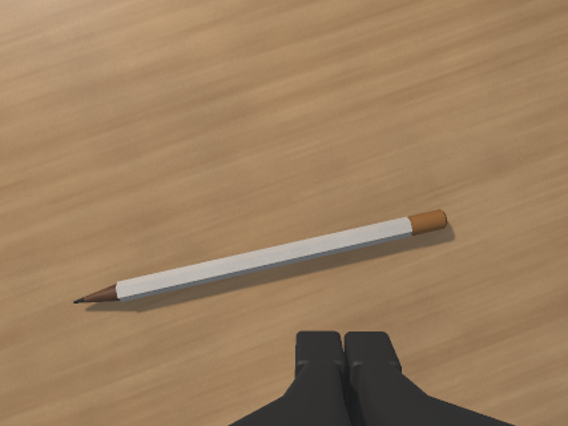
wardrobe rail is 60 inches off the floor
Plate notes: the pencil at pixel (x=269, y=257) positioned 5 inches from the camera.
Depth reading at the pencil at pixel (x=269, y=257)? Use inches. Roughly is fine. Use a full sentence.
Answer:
The range from the camera to the pencil at pixel (x=269, y=257) is 5 inches.
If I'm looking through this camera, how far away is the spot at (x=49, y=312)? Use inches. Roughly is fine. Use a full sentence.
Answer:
In camera coordinates, the spot at (x=49, y=312) has a depth of 5 inches.
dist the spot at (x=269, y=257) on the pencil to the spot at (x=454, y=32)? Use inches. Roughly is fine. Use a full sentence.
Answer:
The Euclidean distance from the spot at (x=269, y=257) on the pencil to the spot at (x=454, y=32) measures 3 inches.
